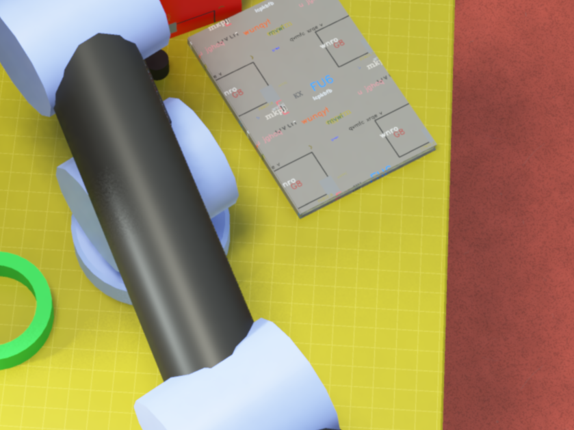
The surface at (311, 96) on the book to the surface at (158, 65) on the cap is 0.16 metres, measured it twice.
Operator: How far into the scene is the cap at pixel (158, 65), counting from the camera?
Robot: 2.14 metres
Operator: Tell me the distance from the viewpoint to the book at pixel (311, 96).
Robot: 2.14 metres
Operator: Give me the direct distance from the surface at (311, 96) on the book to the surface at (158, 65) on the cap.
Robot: 0.16 metres
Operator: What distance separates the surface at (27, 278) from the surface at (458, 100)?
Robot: 1.3 metres
